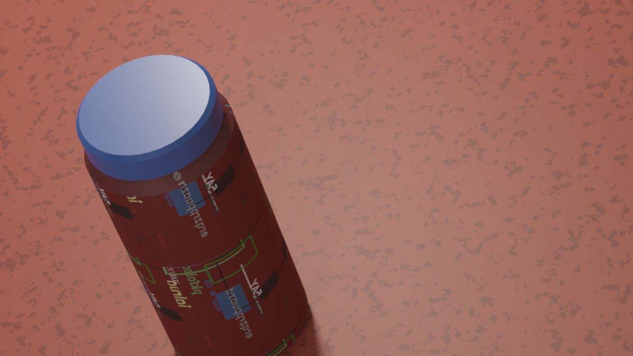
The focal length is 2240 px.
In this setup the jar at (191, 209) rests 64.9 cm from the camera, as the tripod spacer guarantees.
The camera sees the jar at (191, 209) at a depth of 64.9 cm.
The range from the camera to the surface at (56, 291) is 75.4 cm.
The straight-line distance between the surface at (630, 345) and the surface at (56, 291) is 19.7 cm.
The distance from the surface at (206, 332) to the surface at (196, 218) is 5.2 cm.
